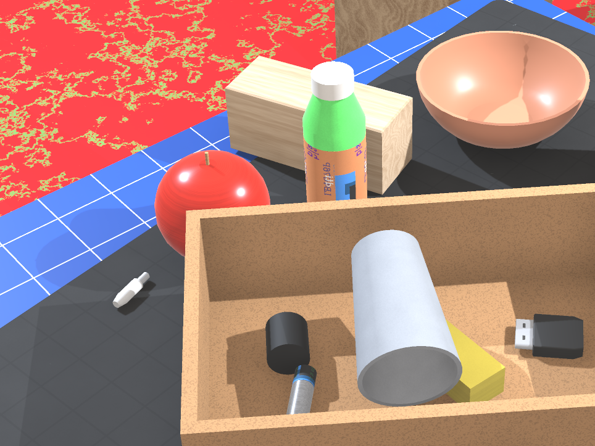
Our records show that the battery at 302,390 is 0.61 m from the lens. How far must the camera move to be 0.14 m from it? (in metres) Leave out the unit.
0.47
